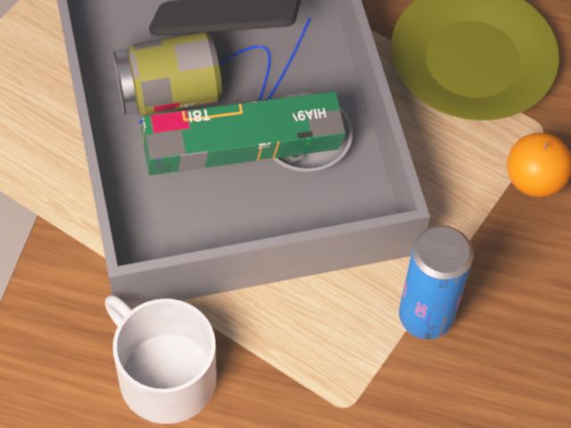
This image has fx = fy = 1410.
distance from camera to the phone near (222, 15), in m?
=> 1.42
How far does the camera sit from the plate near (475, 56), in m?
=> 1.48
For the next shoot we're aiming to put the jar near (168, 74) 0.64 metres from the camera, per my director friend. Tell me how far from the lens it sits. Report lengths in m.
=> 1.38
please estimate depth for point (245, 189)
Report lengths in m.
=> 1.4
